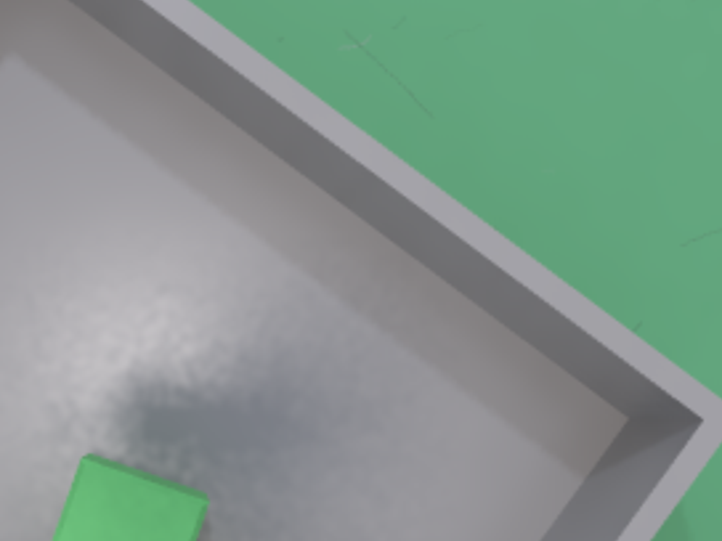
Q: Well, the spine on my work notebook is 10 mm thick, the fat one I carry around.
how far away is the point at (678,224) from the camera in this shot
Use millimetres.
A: approximately 228 mm
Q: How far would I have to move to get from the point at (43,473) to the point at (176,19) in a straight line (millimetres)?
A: approximately 83 mm
